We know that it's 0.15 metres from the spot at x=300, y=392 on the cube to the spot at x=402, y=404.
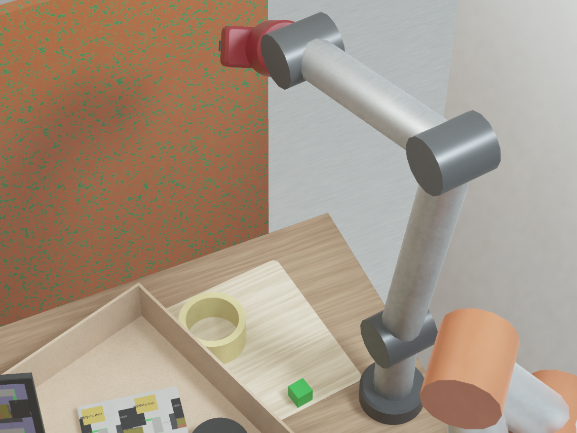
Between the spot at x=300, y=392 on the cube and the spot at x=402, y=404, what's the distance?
0.15 metres
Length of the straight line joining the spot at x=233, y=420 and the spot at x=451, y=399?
Approx. 0.53 metres
